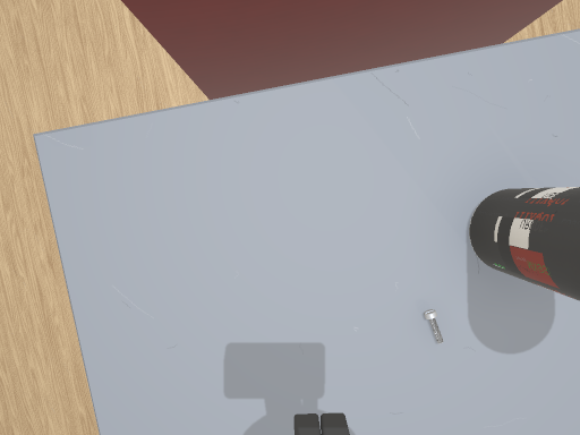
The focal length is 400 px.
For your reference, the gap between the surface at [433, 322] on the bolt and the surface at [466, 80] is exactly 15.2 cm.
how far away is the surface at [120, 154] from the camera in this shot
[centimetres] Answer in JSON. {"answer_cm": 25.4}
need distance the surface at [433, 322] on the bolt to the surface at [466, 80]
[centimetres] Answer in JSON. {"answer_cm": 15.2}
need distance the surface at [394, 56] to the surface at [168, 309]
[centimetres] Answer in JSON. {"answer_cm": 87.5}
